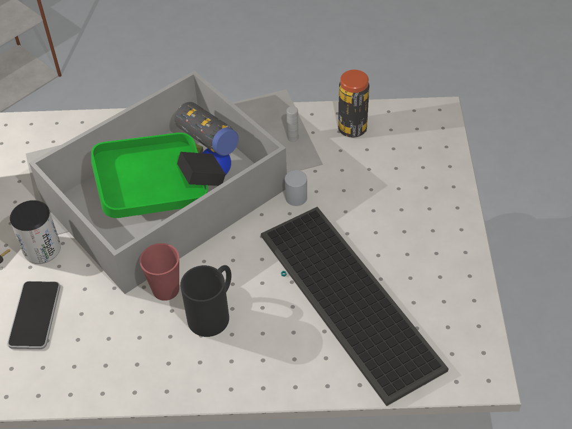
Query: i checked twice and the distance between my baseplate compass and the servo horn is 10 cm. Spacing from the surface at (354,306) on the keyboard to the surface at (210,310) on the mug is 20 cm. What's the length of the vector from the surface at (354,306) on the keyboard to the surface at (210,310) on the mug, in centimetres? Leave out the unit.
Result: 20
